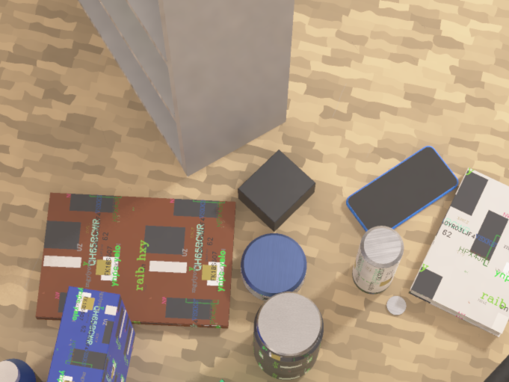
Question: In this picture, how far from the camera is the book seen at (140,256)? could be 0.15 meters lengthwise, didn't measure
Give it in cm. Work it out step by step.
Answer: Actual span ~ 24.6 cm
Opposite edges: (42, 255), (232, 265)
Span in the image = sqrt((232 - 42)**2 + (265 - 255)**2) = 190 px
Focal length ~ 1220 px
Depth = focal length * actual span / span in the image = 1220 * 24.6 / 190 = 158.0 cm
